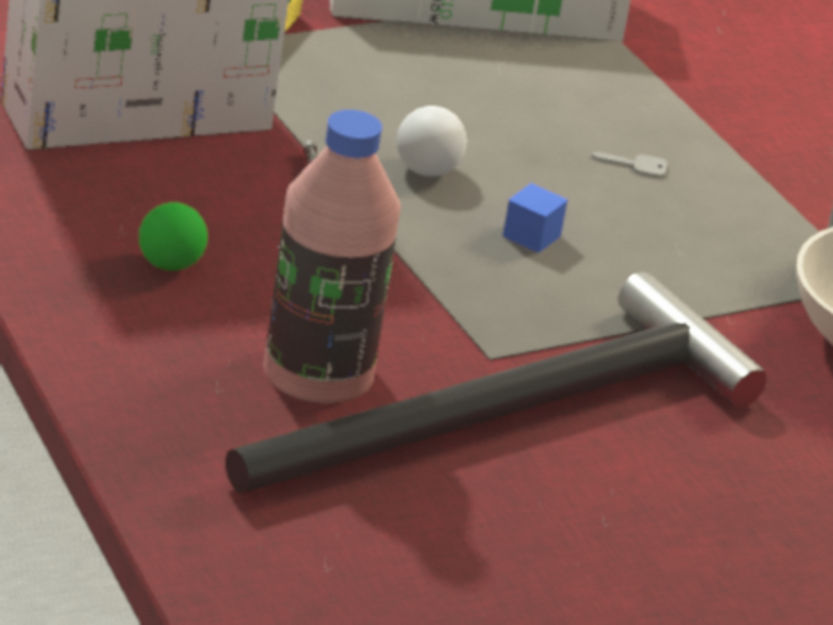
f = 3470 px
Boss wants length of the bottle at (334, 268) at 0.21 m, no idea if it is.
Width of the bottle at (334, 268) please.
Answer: About 0.06 m across.
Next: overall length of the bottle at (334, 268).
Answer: Looks like 0.17 m.
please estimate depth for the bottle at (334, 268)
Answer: Maybe 1.92 m.
